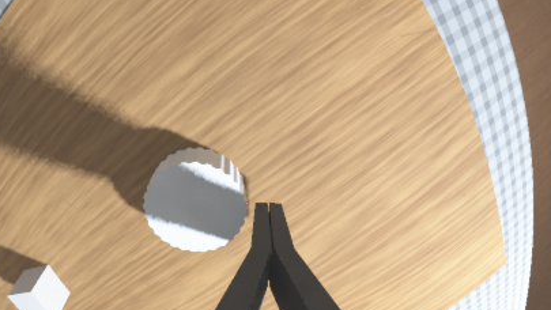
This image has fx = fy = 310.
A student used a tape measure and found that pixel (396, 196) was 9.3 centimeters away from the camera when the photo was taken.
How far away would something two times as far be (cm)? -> 18.6
